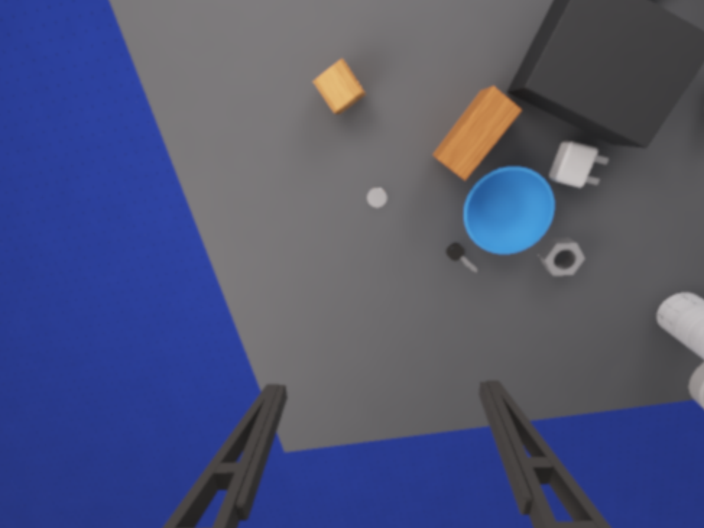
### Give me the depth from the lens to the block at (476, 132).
30.9 cm

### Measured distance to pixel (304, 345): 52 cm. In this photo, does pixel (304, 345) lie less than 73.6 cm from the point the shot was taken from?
yes

